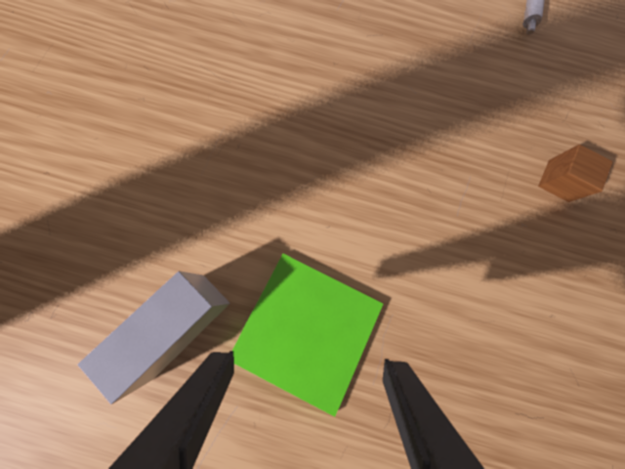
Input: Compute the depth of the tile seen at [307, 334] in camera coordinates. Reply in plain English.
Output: The distance between the lens and the tile seen at [307, 334] is 0.173 m.
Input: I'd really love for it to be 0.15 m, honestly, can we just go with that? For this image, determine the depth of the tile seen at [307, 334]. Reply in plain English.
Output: The distance from the camera to the tile seen at [307, 334] is 0.173 m.
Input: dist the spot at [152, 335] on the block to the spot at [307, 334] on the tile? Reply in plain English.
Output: Measured point to point, the spot at [152, 335] on the block and the spot at [307, 334] on the tile are 0.084 m apart.
